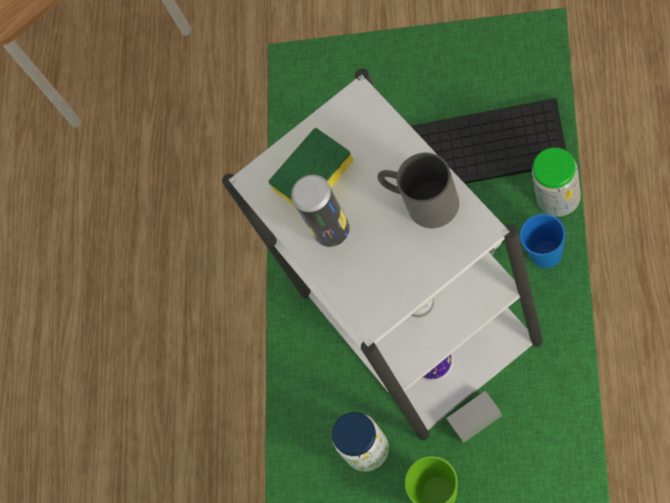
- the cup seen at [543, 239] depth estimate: 7.7 ft
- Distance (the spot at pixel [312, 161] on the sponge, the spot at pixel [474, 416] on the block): 1.9 ft
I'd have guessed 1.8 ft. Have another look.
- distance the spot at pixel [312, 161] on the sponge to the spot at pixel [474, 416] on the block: 1.9 ft
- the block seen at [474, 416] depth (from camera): 7.3 ft
